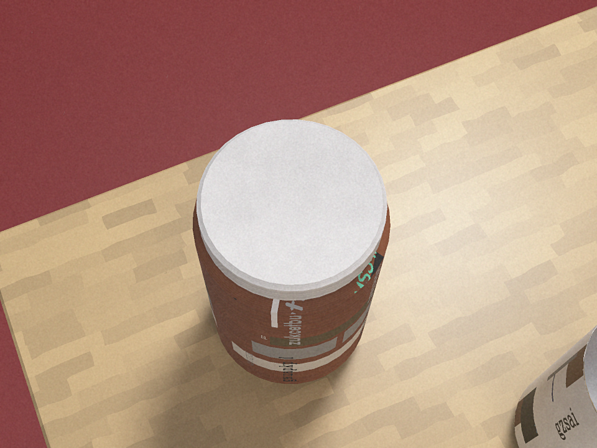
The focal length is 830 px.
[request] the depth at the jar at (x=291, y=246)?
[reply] About 32.8 cm.
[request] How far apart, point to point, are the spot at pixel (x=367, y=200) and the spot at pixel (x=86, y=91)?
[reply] About 126.5 cm.
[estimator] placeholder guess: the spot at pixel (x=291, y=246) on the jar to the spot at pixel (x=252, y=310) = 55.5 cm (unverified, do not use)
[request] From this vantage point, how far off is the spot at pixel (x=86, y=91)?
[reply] About 151 cm.
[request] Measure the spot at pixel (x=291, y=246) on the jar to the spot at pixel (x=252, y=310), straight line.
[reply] About 3.5 cm.
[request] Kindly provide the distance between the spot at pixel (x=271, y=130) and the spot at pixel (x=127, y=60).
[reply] About 125.7 cm.
